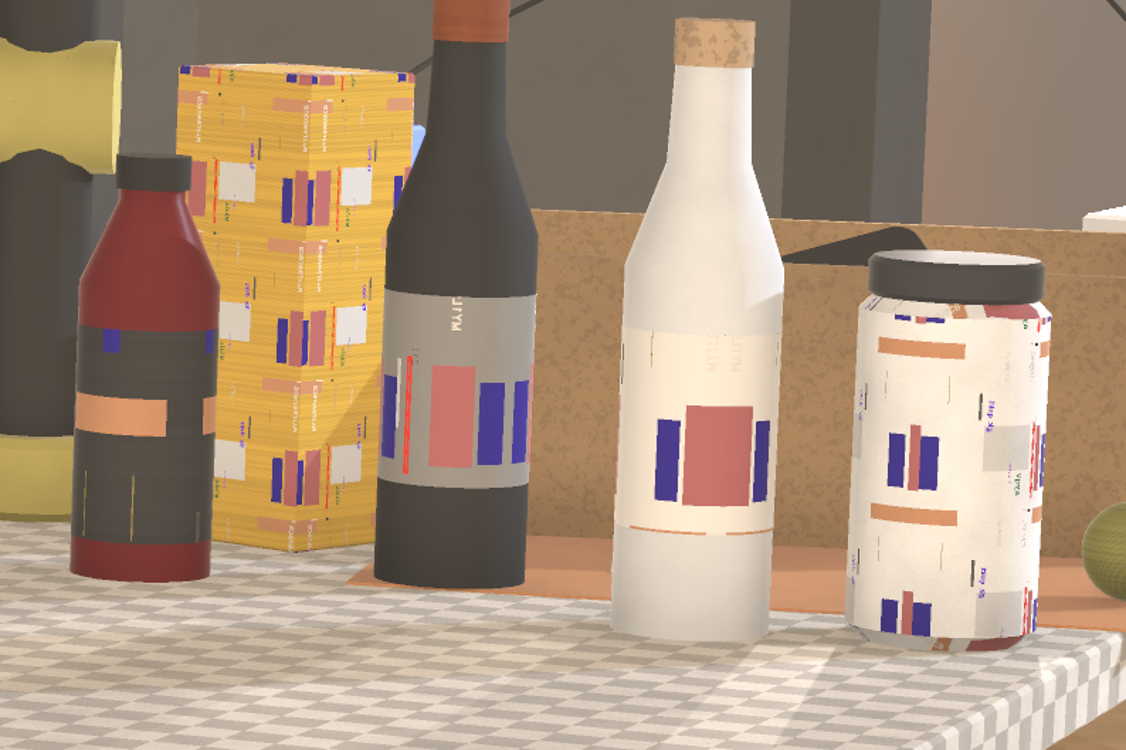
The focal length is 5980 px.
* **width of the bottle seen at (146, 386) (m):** 0.05
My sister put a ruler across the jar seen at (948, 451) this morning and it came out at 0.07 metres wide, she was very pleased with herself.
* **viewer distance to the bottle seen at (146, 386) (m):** 2.29
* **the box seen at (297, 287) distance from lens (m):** 2.39
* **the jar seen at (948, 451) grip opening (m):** 0.07
